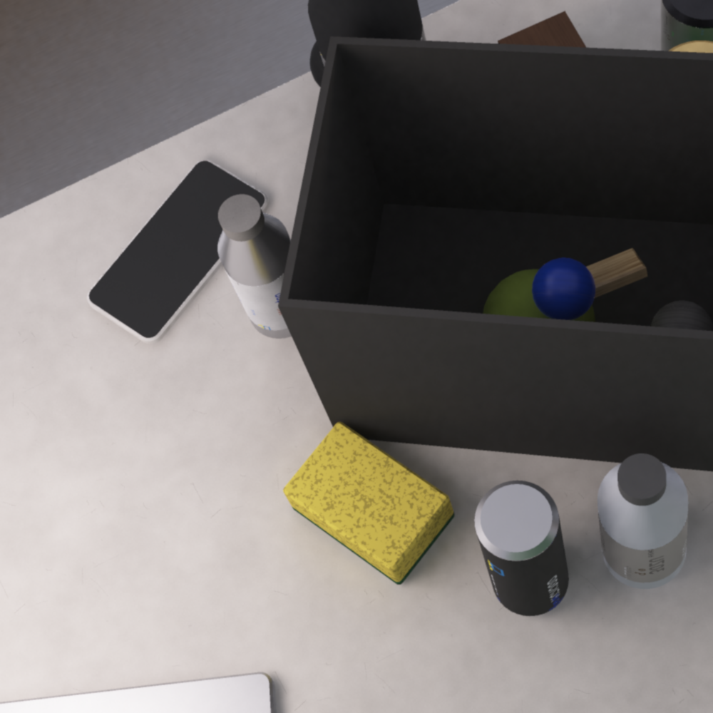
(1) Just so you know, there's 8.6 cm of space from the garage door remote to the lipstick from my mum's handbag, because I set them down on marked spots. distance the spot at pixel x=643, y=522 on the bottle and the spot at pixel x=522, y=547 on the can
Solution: 7.9 cm
